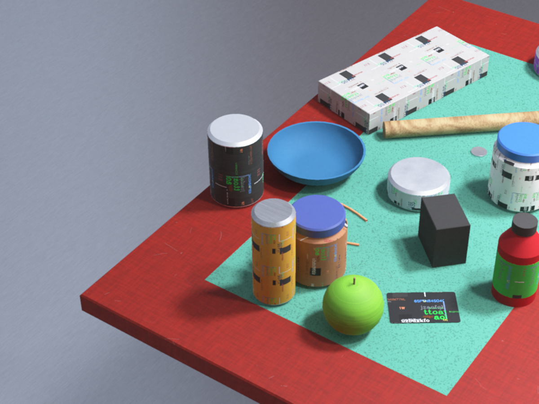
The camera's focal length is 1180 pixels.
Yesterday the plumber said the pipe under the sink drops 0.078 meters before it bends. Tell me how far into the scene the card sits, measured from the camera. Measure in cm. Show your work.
True span ~ 8.6 cm
Endpoints: (388, 308), (458, 307)
Apparent span = sqrt((458 - 388)**2 + (308 - 307)**2) = 70 px
Depth = focal length * true span / apparent span = 1180 * 8.6 / 70 = 145.0 cm
